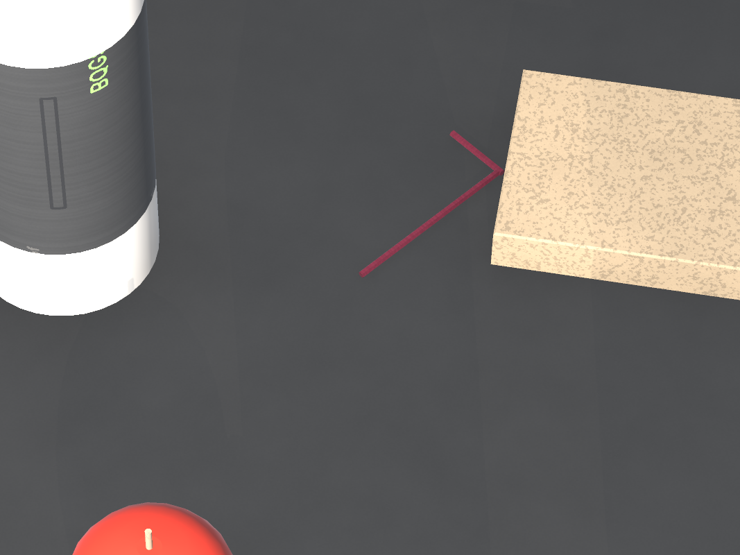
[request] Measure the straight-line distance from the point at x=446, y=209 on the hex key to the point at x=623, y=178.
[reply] Approximately 0.07 meters.
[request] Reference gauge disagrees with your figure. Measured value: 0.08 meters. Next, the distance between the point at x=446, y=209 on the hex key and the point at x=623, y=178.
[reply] 0.08 meters, as you mentioned.
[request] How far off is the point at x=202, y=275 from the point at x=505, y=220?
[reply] 0.14 meters
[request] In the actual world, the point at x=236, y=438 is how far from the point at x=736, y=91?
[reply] Straight line: 0.3 meters.
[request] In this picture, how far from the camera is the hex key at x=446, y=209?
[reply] 1.39 meters.
